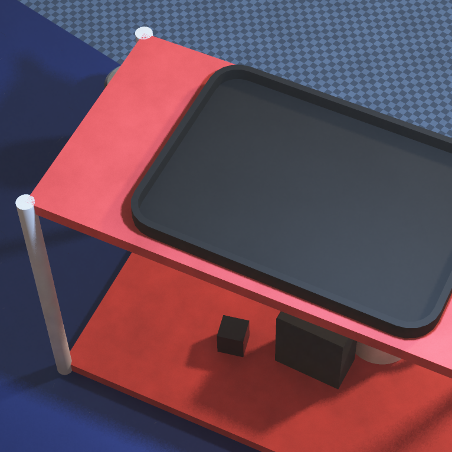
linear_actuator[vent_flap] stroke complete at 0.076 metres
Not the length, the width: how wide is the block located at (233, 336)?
0.033 metres.
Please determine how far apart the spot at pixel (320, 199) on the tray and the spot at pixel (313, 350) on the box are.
0.237 metres.
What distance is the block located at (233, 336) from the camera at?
1.377 metres.
